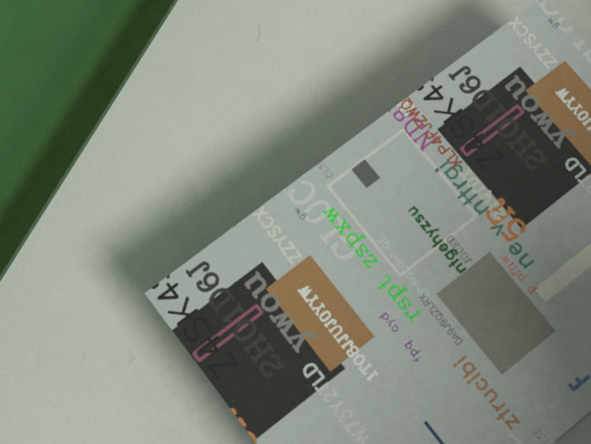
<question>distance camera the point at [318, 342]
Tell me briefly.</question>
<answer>It's about 31.9 centimetres away.</answer>
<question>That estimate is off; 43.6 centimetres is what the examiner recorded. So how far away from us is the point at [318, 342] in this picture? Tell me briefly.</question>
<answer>43.6 centimetres.</answer>
